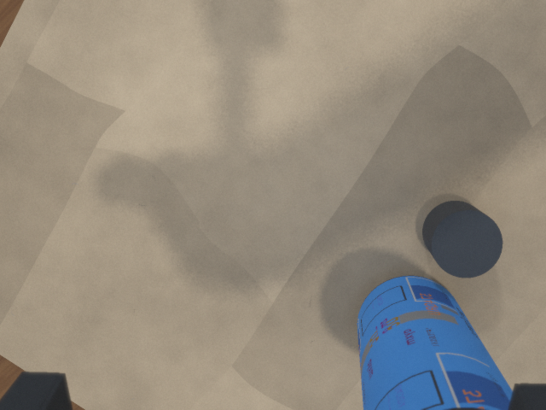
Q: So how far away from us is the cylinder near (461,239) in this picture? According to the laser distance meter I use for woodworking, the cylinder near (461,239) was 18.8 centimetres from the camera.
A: 18.8 centimetres
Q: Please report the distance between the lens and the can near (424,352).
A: 14.4 centimetres
